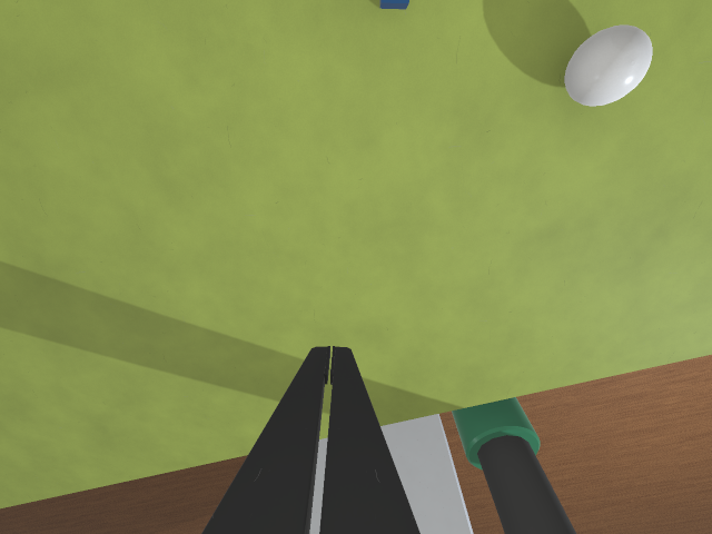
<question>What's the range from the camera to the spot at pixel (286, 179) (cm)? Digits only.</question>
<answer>24.5</answer>
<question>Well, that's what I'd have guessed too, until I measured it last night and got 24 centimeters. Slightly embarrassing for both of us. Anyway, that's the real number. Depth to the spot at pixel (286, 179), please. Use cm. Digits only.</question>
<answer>24</answer>
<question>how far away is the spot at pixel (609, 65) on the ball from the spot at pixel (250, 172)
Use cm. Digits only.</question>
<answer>23.8</answer>
